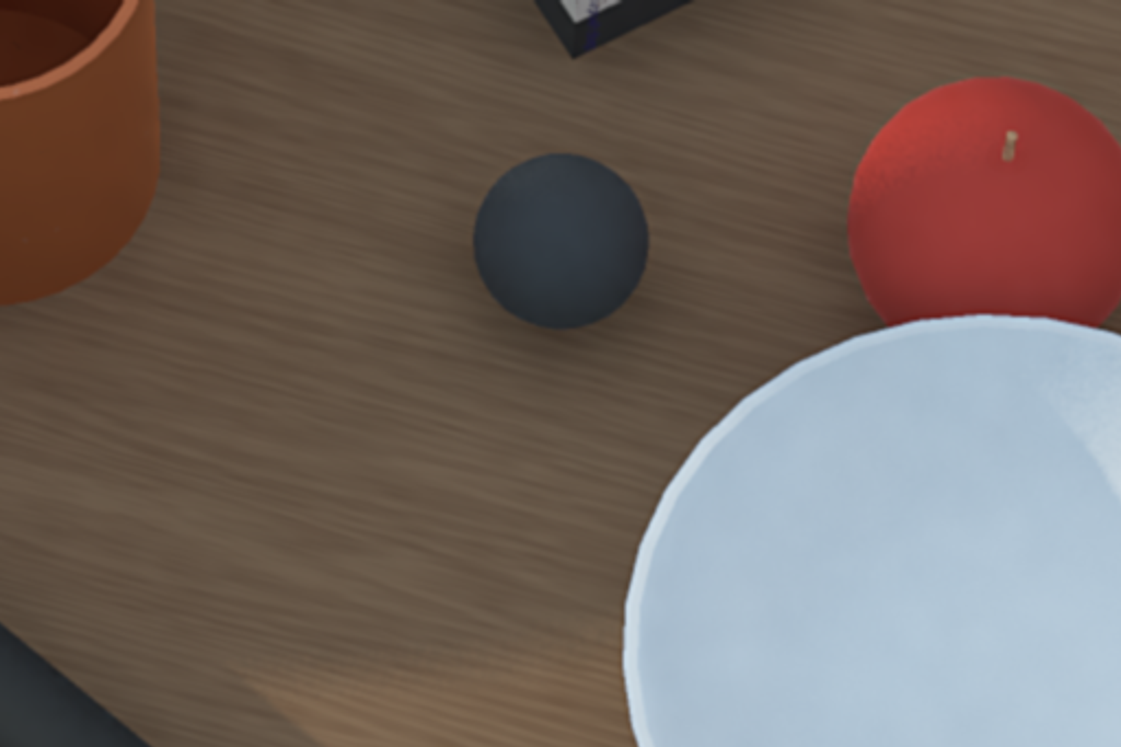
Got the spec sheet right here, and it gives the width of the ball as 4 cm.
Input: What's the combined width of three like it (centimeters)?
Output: 12 cm
